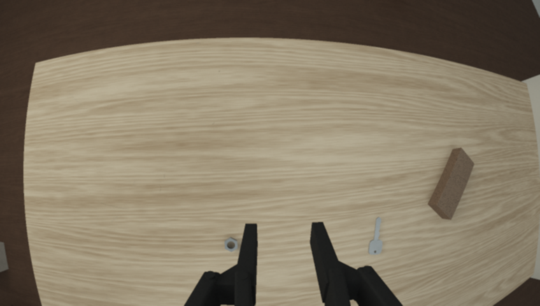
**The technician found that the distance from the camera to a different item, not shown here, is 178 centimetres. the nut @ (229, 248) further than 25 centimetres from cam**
Yes.

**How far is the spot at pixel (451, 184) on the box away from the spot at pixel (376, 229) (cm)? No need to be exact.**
Approx. 15 centimetres.

